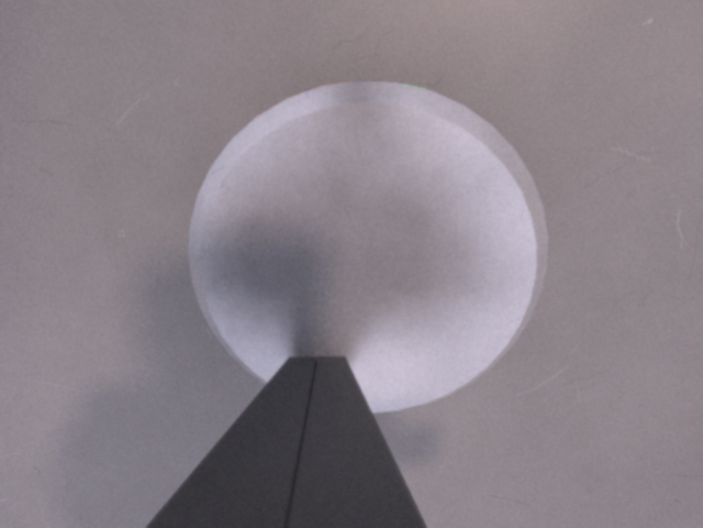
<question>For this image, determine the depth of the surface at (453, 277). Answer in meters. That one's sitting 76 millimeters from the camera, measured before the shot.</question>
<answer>0.076 m</answer>
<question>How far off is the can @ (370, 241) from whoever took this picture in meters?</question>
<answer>roughly 0.074 m</answer>
